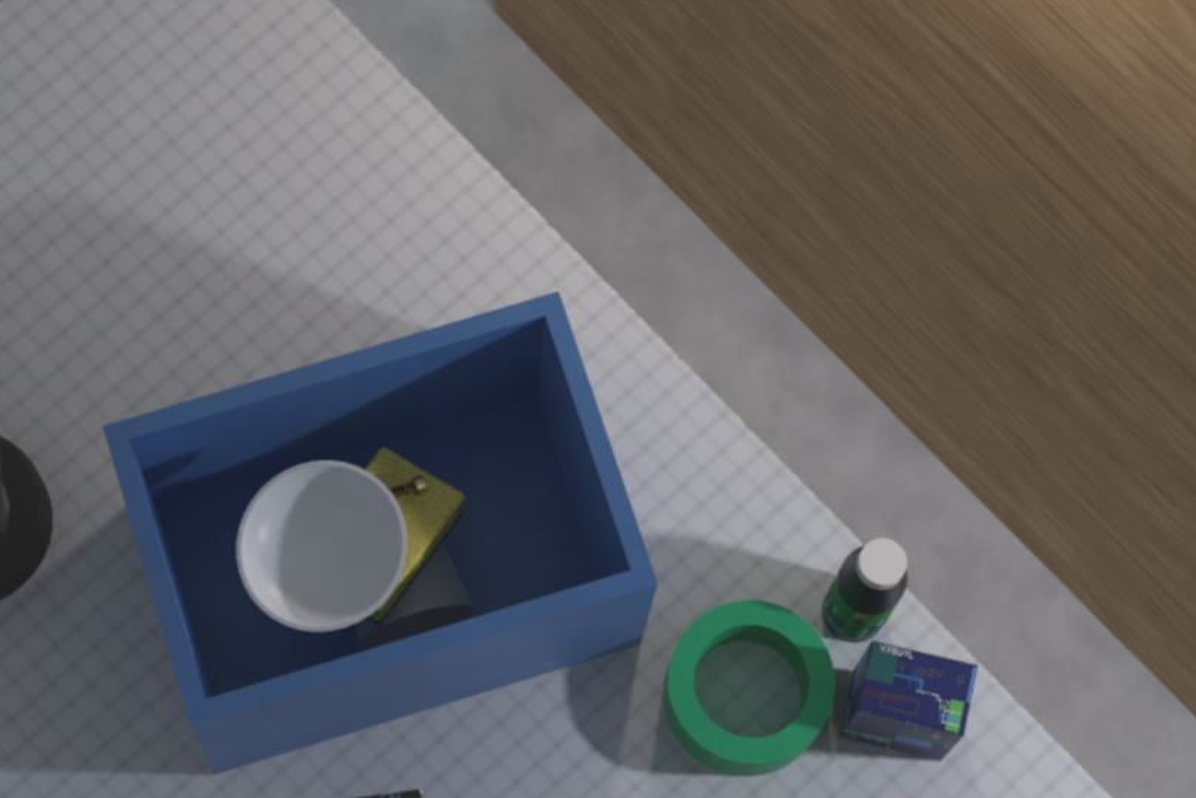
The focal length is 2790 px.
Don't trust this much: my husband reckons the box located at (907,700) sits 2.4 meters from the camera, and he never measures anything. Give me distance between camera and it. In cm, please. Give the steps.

Physical size ≈ 7.6 cm
Endpoints: (850, 687), (967, 714)
Size in pixels = √((967 - 850)² + (714 - 687)²) = 120 px
Depth = focal length · physical size / size in pixels = 2790 · 7.6 / 120 = 176.7 cm
